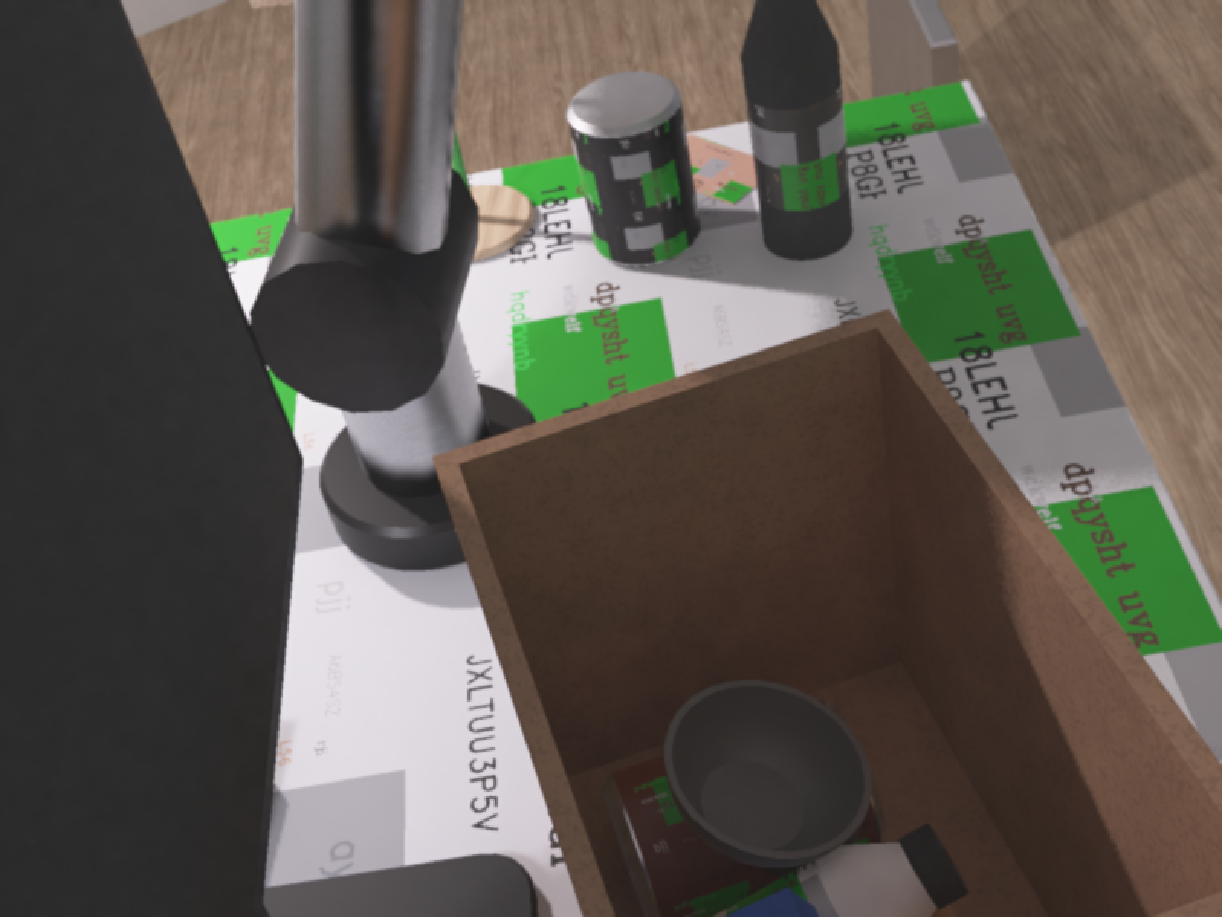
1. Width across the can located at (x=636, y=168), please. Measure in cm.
approximately 7cm
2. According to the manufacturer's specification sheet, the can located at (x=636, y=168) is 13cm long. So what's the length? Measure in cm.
13cm
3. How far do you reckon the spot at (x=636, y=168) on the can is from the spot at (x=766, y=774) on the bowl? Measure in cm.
approximately 50cm
